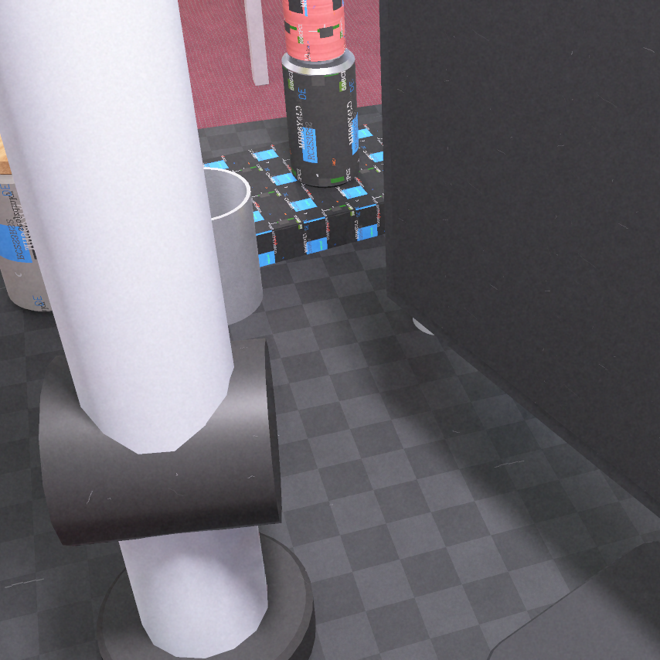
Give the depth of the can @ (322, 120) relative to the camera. Roughly 944mm.
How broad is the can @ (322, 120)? Roughly 64mm.
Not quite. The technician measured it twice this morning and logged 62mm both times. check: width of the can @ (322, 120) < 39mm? No.
